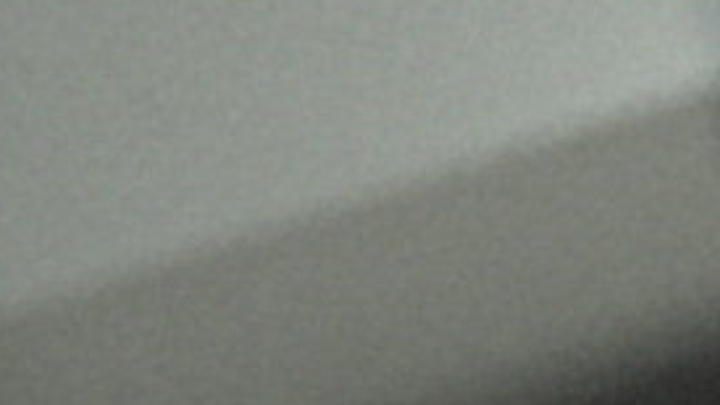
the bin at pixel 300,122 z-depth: 23cm
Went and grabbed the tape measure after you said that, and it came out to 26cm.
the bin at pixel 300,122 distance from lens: 26cm
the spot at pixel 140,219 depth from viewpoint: 27cm
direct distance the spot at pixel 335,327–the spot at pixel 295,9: 7cm
